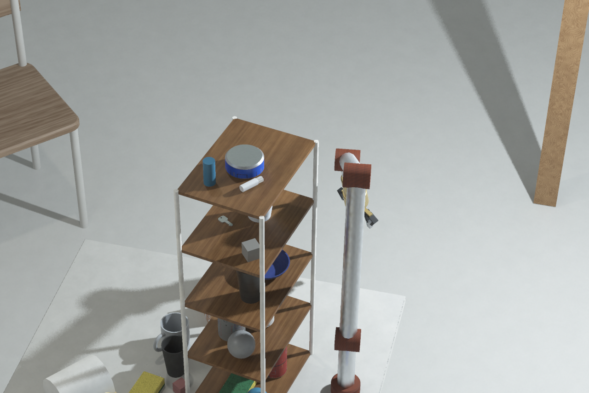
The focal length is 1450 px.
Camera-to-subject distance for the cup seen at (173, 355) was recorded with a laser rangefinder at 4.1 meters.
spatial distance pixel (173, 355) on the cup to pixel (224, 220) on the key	0.52 meters
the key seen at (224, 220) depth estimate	3.79 meters
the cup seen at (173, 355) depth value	4.1 meters
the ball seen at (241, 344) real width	0.07 meters
